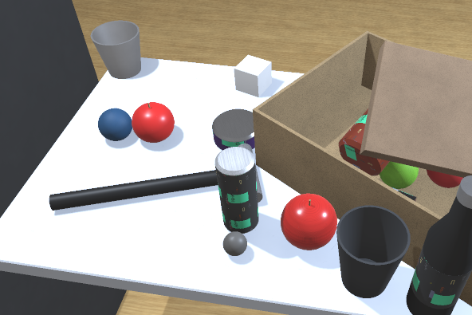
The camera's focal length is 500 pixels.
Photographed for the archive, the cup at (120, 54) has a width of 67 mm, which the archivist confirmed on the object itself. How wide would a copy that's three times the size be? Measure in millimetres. 201 mm.
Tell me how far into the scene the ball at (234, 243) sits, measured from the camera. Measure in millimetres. Approximately 606 mm.
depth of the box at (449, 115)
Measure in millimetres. Approximately 598 mm.
